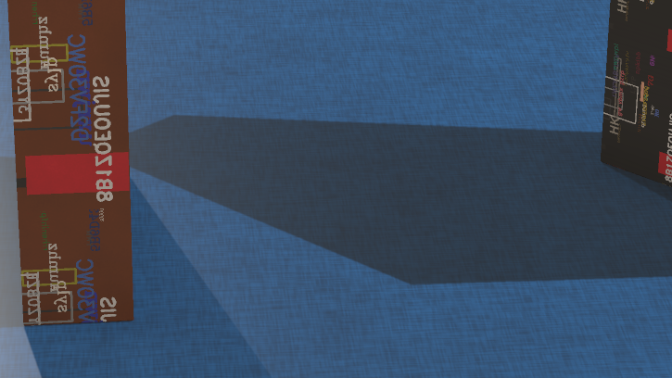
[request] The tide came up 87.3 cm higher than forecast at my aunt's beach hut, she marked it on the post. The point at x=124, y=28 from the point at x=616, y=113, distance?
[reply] The distance is about 34.2 cm.
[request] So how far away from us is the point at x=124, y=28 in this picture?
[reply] The camera is 117.2 cm from the point at x=124, y=28.
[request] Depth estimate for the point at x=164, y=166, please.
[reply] Close to 140.5 cm.
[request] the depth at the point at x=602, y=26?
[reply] It's 160.8 cm away.
